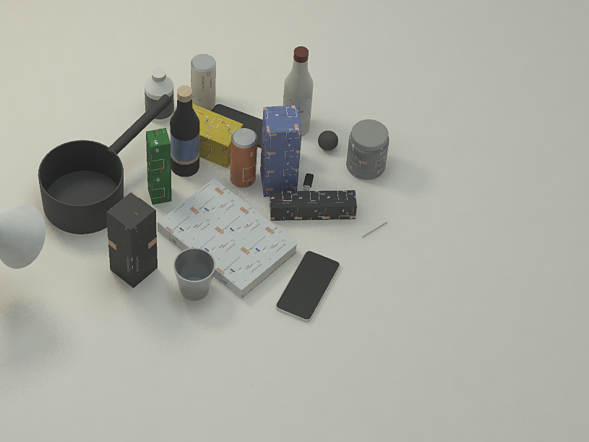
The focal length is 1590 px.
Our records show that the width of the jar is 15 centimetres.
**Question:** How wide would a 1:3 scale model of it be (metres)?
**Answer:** 0.05 metres

